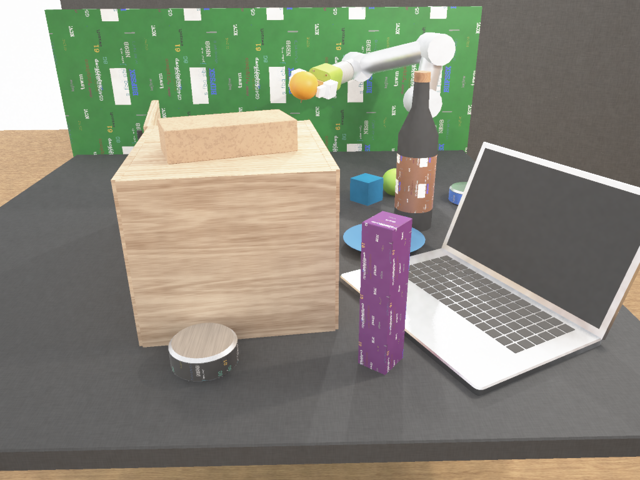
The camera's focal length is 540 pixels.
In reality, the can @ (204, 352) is 0.082m wide.
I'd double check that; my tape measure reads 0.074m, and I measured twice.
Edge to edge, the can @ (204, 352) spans 0.074m.
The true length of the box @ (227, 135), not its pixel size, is 0.162m.
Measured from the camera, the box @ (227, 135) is 0.635m away.
